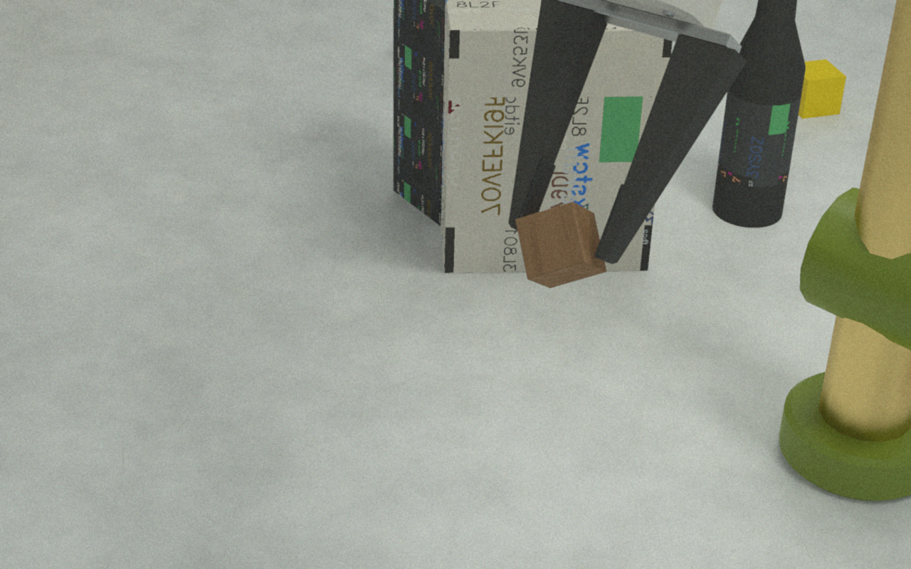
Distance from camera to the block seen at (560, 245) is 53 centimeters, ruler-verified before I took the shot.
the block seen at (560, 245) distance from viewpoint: 53 centimeters
